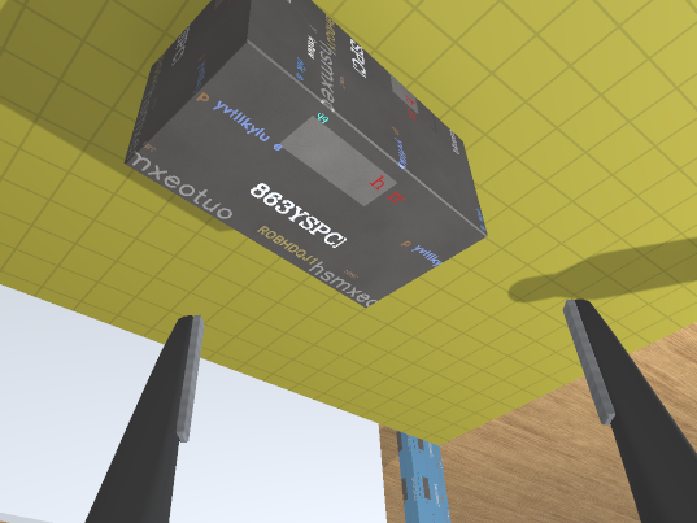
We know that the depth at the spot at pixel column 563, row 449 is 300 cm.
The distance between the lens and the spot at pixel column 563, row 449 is 300 cm.
